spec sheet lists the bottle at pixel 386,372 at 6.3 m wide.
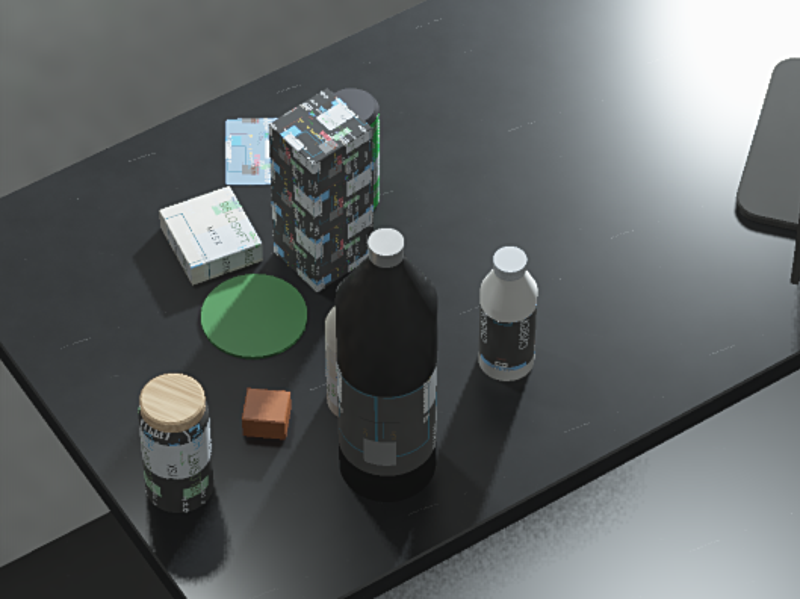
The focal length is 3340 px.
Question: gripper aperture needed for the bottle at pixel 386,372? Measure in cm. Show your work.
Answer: 6.3 m can't be right, so I'll go by the picture.
Depth: about 288.6 cm
Opposite edges: (337, 365), (436, 365)
Size in the image = 436 - 337 = 99 px
Physical size = depth * size in the image / focal length = 288.6 * 99 / 3340 = 8.6 cm
